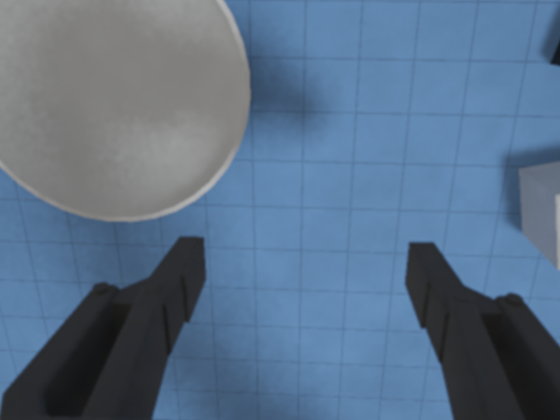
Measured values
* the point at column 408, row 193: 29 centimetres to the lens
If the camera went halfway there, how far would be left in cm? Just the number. 14.5
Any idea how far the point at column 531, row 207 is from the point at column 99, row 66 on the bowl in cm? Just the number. 28.6
